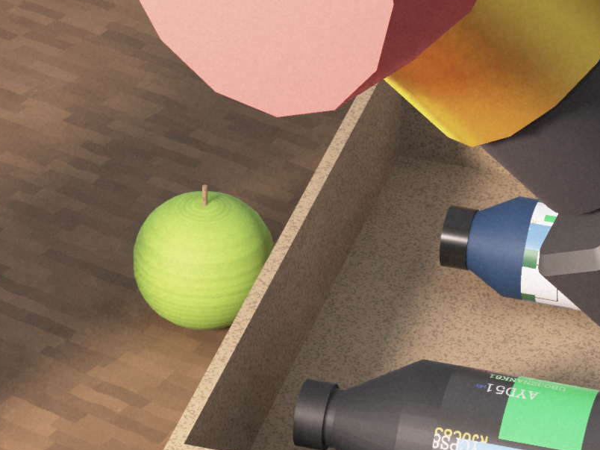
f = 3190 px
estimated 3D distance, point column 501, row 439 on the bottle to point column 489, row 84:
20.1 in.
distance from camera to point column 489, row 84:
33.7 in.
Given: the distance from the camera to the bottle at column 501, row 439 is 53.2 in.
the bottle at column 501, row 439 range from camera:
53.2 in.
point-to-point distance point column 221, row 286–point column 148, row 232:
1.7 in.
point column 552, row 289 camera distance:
59.6 in.
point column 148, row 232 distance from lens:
58.9 in.
